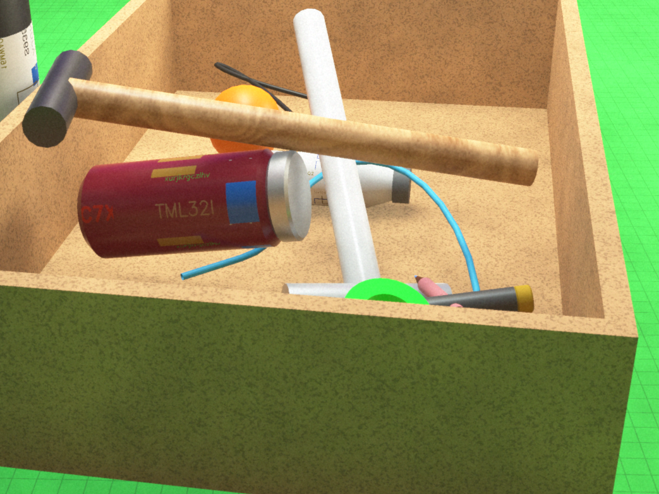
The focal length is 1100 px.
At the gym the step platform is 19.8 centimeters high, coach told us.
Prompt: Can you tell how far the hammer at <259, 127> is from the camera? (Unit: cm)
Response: 70.5 centimeters

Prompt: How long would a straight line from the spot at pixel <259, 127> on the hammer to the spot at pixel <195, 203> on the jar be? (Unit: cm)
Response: 6.5 centimeters

